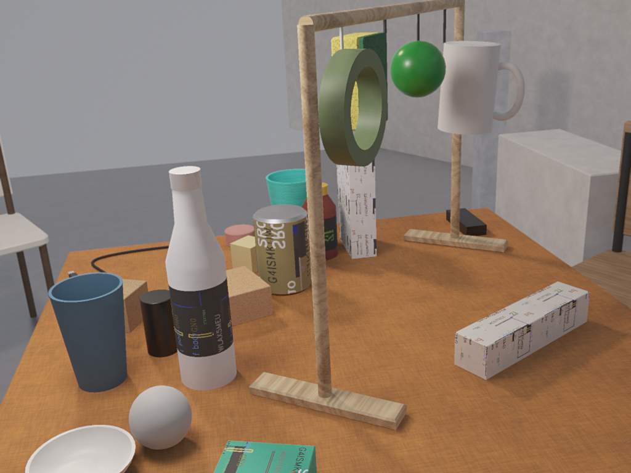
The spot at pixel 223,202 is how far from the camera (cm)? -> Approximately 428.1 centimeters
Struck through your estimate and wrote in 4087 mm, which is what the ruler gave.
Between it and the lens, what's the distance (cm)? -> 408.7 centimeters
